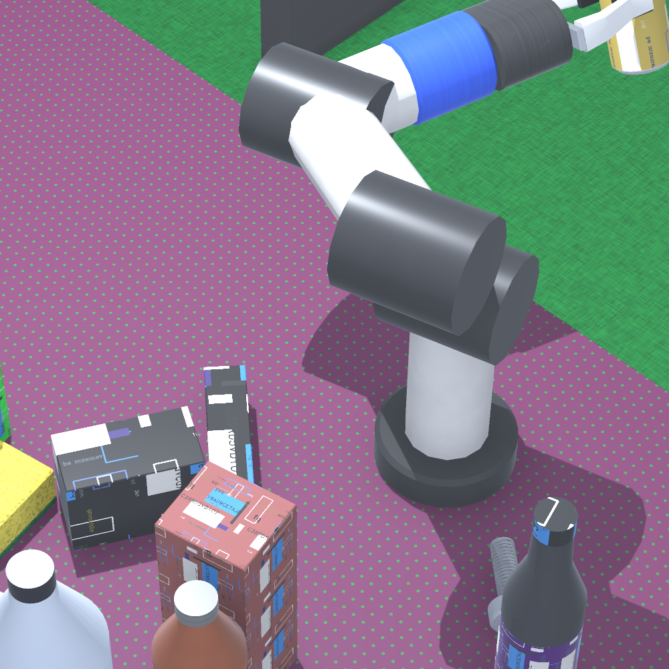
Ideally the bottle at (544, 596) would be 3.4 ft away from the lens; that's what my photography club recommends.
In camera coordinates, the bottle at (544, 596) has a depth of 5.1 ft.
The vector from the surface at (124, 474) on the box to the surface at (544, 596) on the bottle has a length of 1.2 ft.
